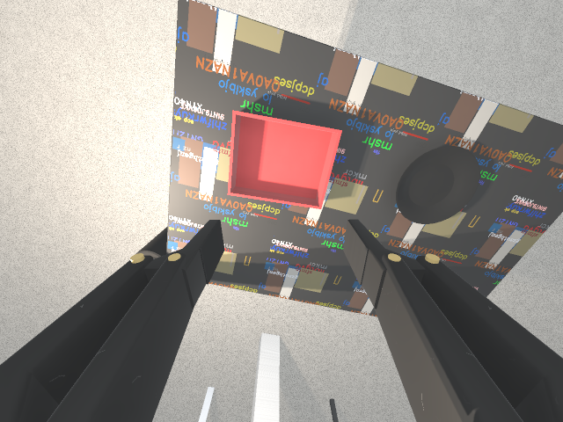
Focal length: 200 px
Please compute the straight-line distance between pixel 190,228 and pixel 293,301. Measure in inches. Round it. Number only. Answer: 52
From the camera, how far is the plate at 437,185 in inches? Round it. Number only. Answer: 17
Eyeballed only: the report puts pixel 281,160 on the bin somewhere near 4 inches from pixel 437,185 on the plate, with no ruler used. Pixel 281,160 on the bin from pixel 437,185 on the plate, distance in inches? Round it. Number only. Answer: 14
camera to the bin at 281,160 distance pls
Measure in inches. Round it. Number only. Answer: 17
